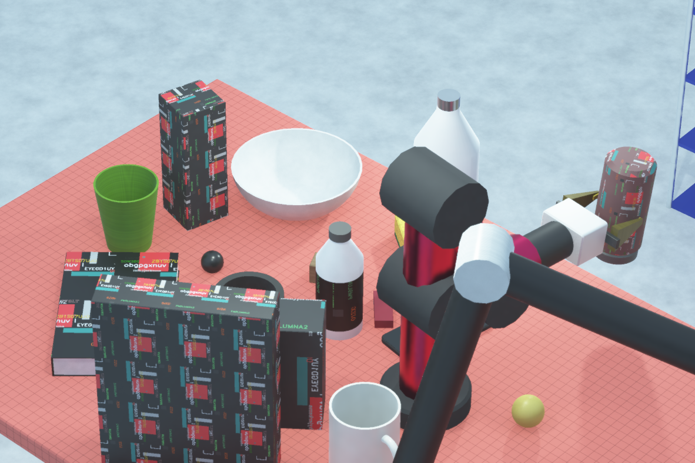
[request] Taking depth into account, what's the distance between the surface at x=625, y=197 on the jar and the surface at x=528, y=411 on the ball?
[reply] Roughly 32 centimeters.
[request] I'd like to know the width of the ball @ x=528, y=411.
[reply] Roughly 4 centimeters.
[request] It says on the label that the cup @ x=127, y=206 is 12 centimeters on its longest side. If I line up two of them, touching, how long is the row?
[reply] 24 centimeters.
